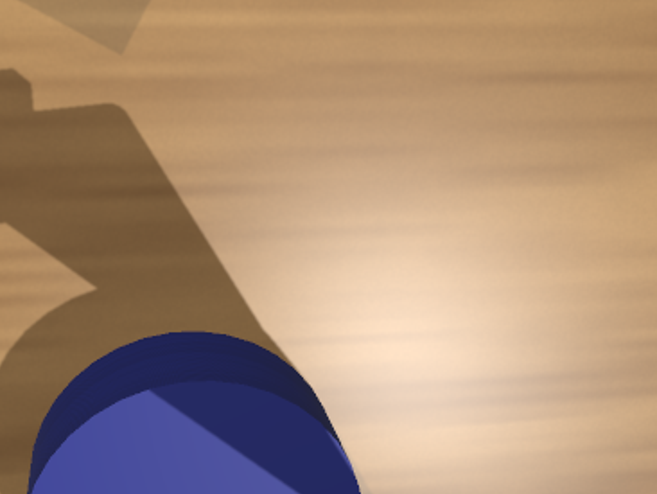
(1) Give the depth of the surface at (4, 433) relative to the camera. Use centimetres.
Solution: 17cm
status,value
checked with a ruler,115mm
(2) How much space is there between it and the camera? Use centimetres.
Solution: 11.5cm
